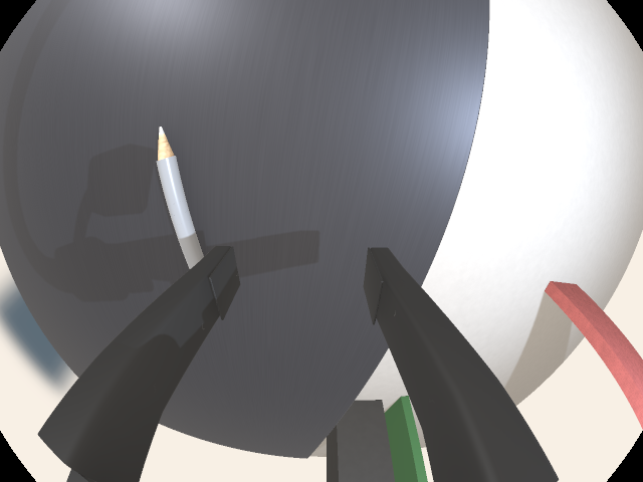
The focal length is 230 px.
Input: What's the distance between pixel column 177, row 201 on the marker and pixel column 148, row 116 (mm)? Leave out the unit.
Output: 63
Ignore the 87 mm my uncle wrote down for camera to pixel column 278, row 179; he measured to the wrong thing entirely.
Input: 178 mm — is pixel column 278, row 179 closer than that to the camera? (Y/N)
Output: Y
